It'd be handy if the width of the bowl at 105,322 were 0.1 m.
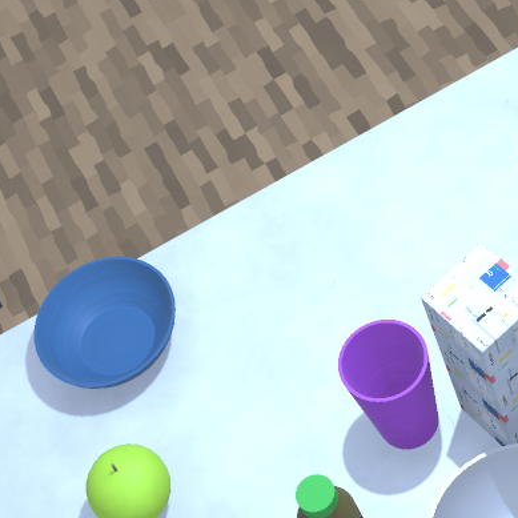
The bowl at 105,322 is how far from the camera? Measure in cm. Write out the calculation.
True size: about 12.4 cm
Edges: (35, 322), (173, 322)
Size in pixels = 173 - 35 = 138 px
Focal length: about 1800 px
Distance from the camera = focal length * true size / size in pixels = 1800 * 12.4 / 138 = 161.7 cm
